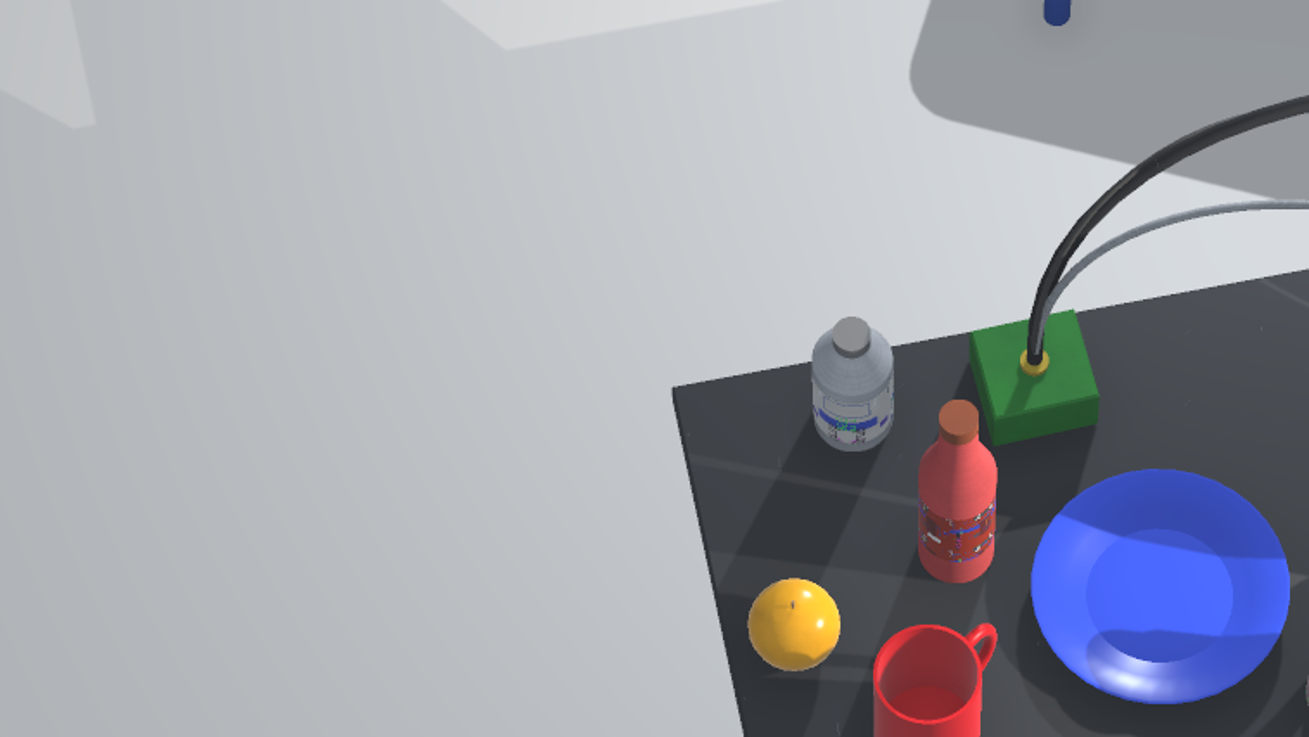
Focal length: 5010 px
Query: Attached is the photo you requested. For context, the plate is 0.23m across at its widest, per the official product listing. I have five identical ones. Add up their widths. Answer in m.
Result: Going by the figure you gave, it's 1.15m.
